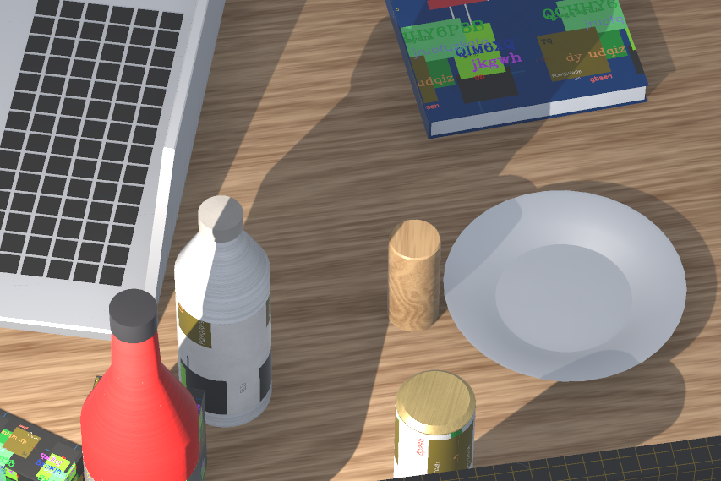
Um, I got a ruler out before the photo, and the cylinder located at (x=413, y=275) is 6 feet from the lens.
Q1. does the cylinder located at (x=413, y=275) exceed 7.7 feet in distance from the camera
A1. no

